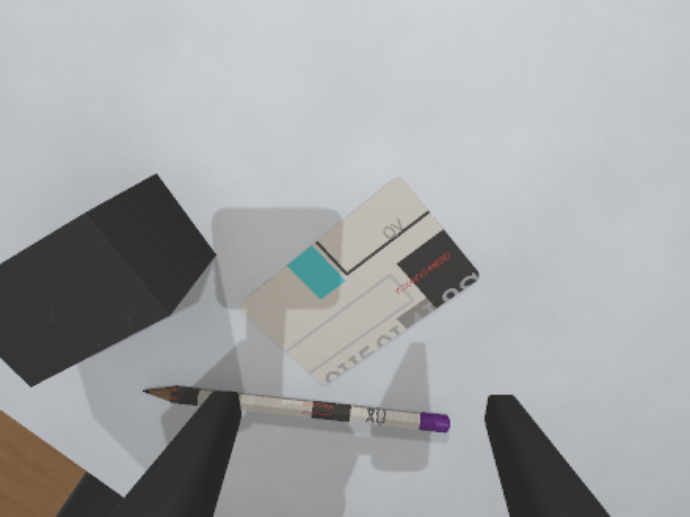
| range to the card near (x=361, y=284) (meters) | 0.186 |
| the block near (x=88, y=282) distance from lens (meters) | 0.138 |
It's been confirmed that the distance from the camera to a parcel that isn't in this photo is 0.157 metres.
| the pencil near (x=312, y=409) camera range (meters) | 0.205 |
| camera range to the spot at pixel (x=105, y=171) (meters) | 0.172 |
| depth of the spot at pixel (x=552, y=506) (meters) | 0.081 |
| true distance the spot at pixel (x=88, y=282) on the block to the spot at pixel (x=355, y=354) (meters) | 0.107 |
